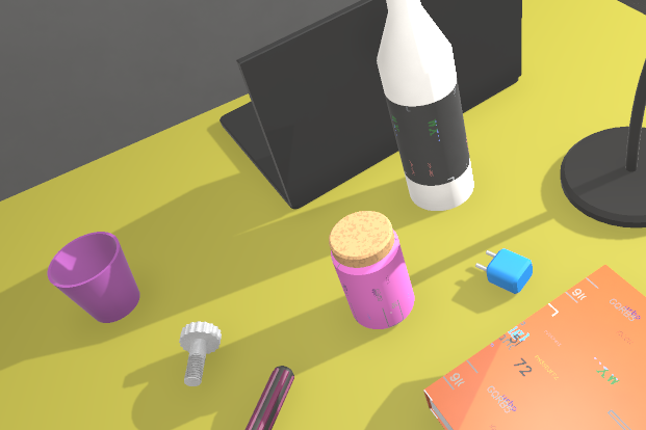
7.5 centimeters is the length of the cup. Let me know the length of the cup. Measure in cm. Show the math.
Physical span = 7.5 cm (as stated)
So the length is 7.5 cm.
